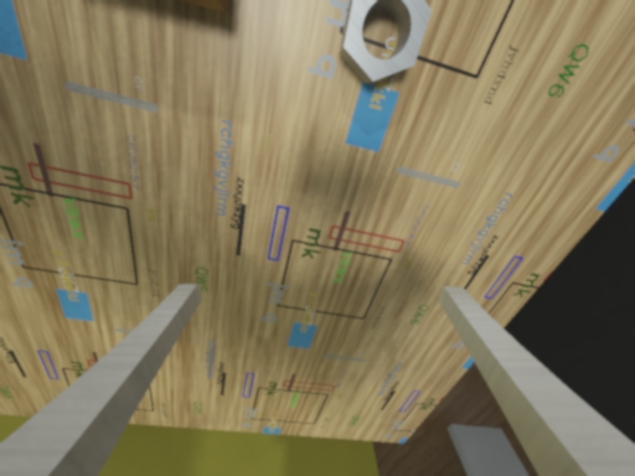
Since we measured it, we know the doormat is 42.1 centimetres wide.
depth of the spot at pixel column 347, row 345 22.5 centimetres
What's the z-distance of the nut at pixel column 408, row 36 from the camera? 10.5 centimetres
